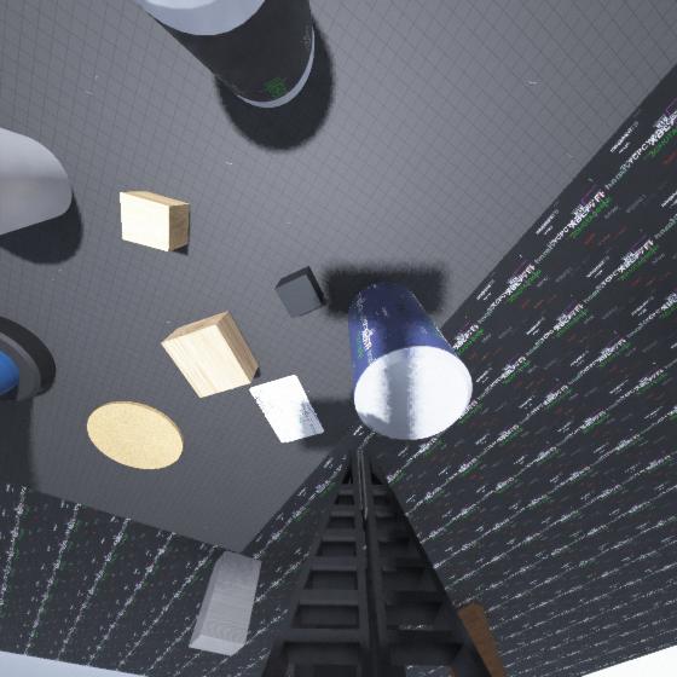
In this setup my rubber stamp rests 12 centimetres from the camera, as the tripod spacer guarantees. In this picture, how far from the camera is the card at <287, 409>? approximately 31.8 centimetres
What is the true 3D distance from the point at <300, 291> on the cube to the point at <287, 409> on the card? approximately 14.9 centimetres
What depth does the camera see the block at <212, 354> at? approximately 24.8 centimetres
